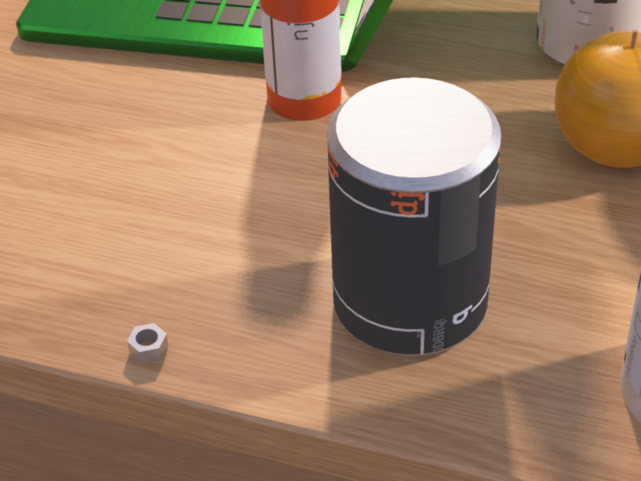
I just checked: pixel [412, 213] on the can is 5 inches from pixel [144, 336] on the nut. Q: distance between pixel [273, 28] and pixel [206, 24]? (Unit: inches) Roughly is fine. around 3 inches
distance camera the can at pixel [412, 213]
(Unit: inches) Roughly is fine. around 18 inches
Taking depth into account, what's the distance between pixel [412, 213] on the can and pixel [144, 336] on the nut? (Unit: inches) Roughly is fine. 5 inches
